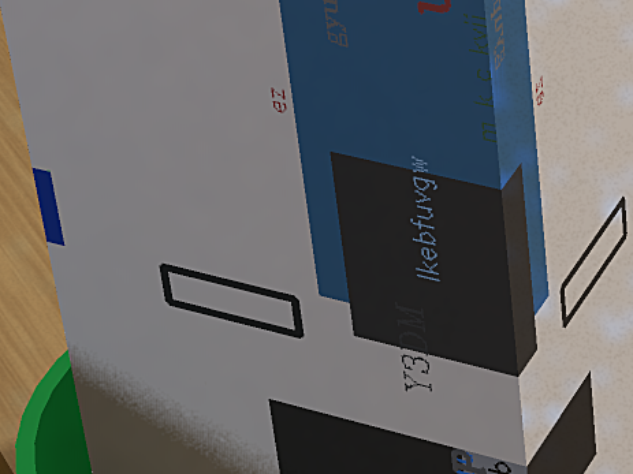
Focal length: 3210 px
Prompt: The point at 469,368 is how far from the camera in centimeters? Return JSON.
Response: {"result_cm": 31}

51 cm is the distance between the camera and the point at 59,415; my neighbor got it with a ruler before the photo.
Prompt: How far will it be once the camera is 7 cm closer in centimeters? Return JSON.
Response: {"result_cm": 44}

